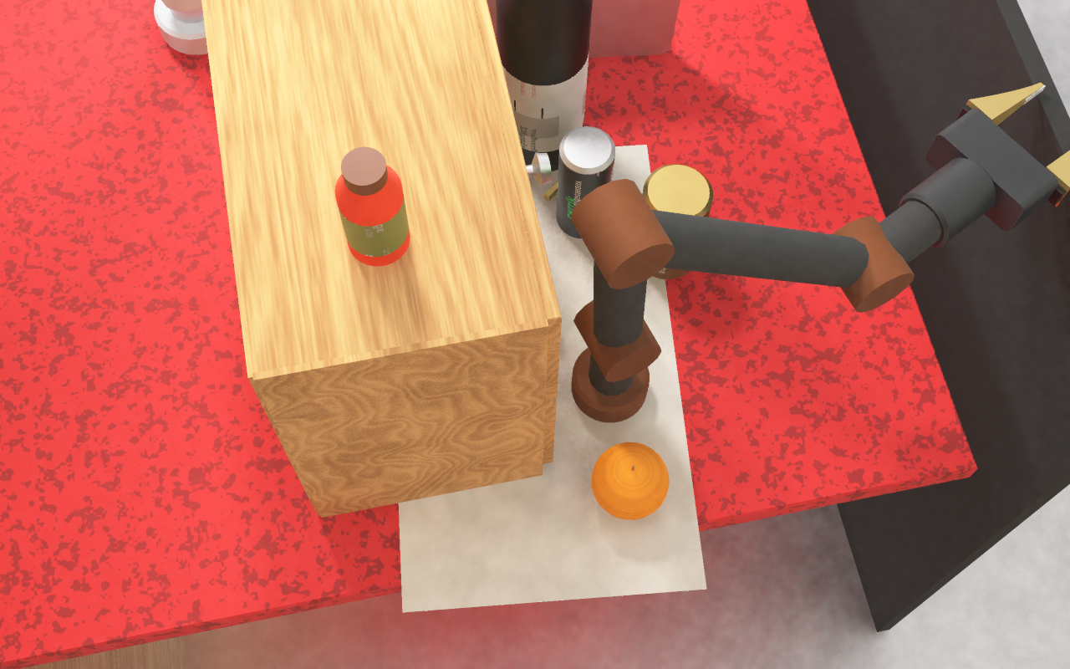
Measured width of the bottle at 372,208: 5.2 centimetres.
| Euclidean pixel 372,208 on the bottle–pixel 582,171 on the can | 43.9 centimetres |
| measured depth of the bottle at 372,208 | 101.2 centimetres |
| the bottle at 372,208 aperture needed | 5.2 centimetres |
